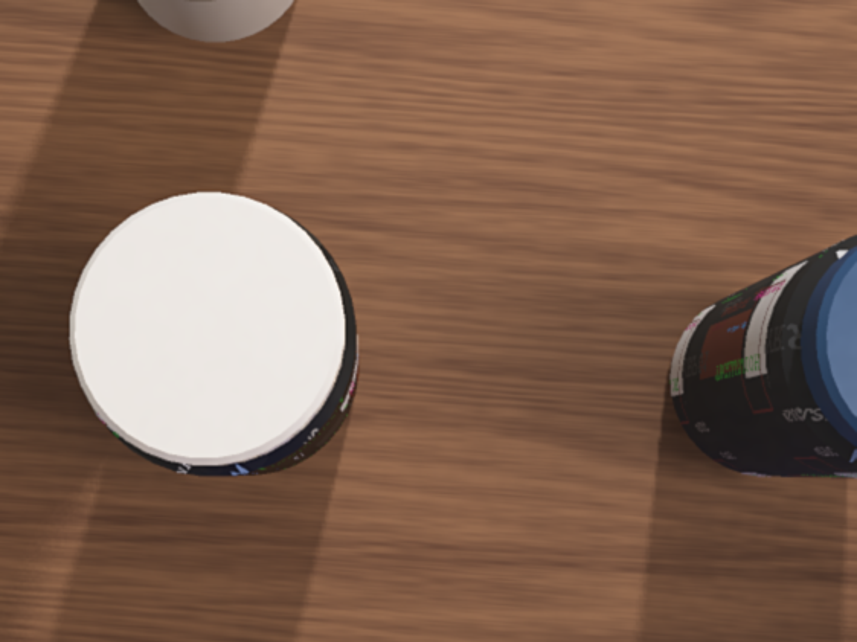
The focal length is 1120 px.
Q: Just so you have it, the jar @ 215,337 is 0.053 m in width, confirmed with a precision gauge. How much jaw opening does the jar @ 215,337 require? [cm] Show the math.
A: Physical size = 5.3 cm (given)
There's nothing to calculate: the width is 5.3 cm.
